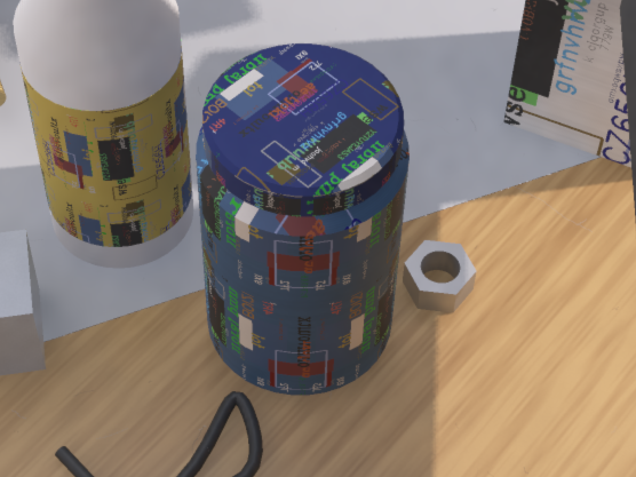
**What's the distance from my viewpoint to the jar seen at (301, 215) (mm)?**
506 mm

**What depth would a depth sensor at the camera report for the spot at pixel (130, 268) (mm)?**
635 mm

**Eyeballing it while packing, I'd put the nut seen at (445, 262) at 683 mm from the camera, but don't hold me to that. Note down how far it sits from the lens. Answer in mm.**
633 mm

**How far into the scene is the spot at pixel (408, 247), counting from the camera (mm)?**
645 mm

